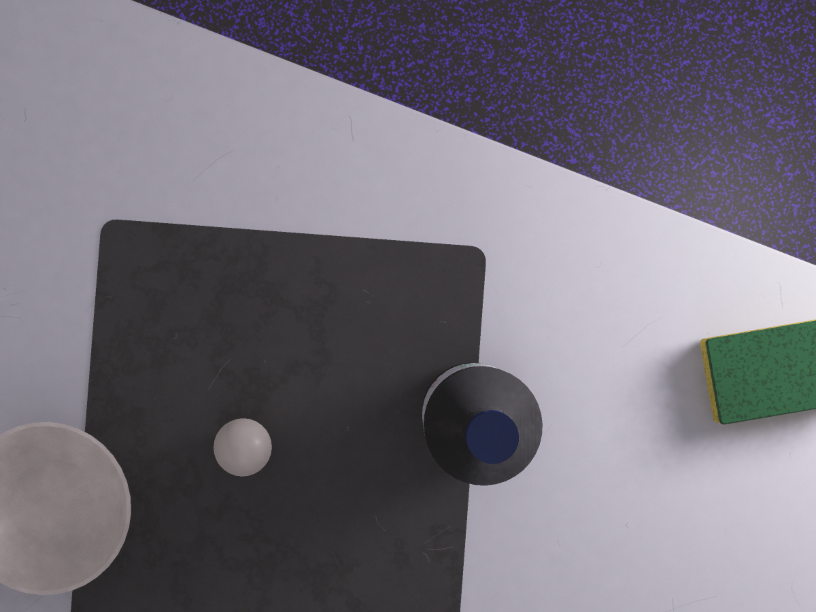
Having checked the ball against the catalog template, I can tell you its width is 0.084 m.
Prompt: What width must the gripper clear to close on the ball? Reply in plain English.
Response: 0.084 m

